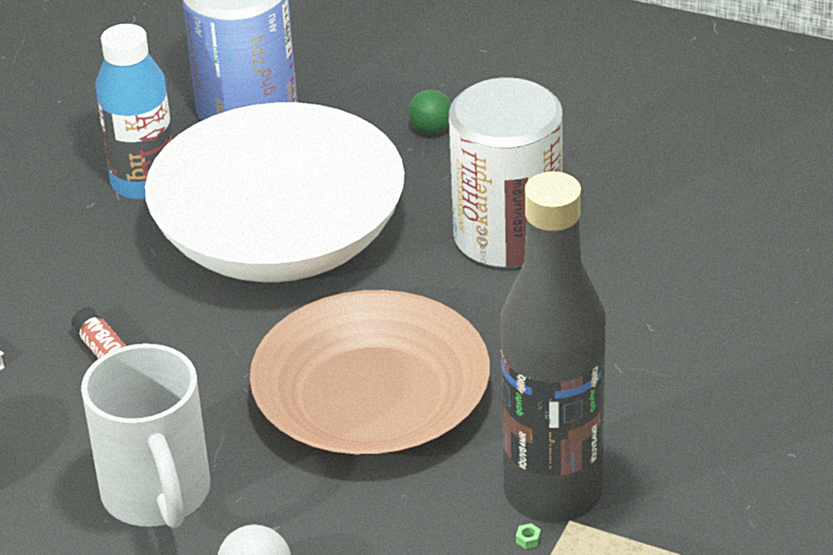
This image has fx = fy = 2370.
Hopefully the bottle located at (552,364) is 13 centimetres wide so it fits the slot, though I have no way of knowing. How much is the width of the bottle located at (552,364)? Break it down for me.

Distance: about 134.5 cm
Edge pixels: (501, 347), (604, 347)
Size in the image = 604 - 501 = 103 px
True size = distance * size in the image / focal length = 134.5 * 103 / 2370 = 5.8 cm
